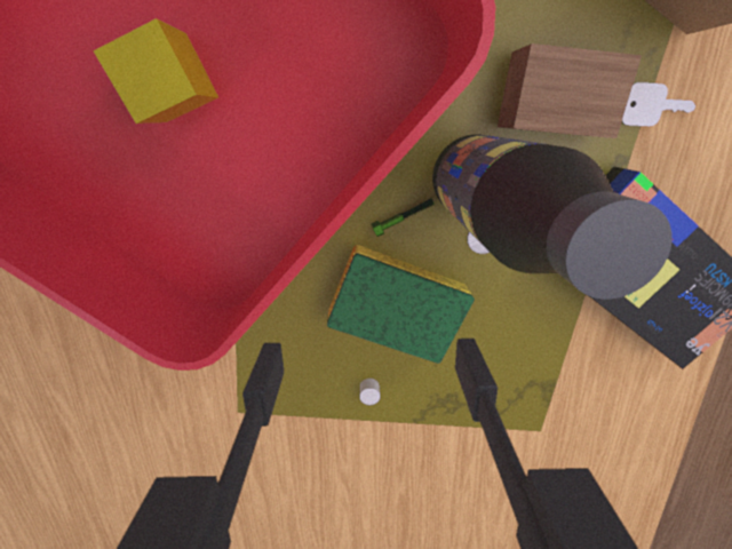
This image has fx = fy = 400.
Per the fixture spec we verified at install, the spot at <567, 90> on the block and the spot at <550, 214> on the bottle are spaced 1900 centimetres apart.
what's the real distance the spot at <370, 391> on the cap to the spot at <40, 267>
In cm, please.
Approximately 22.2 centimetres

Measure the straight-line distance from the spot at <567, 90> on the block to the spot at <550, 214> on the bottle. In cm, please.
1900 centimetres can't be right. It looks like about 13 centimetres.

